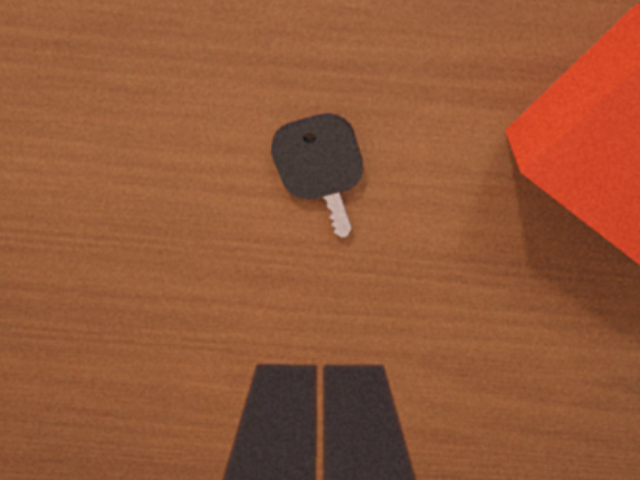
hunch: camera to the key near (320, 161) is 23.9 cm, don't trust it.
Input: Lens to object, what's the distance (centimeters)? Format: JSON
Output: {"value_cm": 20.9}
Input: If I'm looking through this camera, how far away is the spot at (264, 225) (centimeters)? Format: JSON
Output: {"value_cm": 23}
